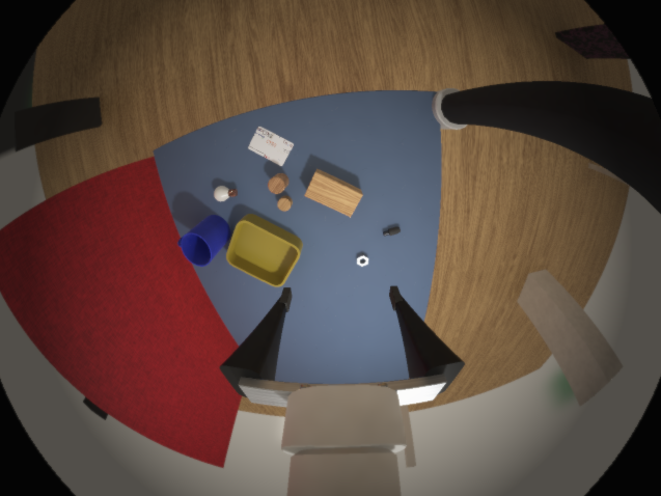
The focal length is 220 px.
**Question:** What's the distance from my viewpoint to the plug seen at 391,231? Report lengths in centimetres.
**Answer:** The depth is 47.9 centimeters.

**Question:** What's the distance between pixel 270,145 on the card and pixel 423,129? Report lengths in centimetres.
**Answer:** My estimate is 31.7 centimeters.

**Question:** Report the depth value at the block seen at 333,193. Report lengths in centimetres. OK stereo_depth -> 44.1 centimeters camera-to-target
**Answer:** It's 44.1 centimeters, as stated.

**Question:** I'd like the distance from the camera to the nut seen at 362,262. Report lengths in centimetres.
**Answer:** The depth is 56.8 centimeters.

